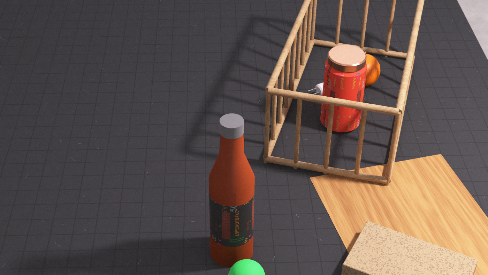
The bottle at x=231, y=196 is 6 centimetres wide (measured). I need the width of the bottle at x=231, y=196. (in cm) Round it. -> 6 centimetres
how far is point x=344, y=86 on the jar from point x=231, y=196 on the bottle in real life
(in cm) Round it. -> 35 centimetres
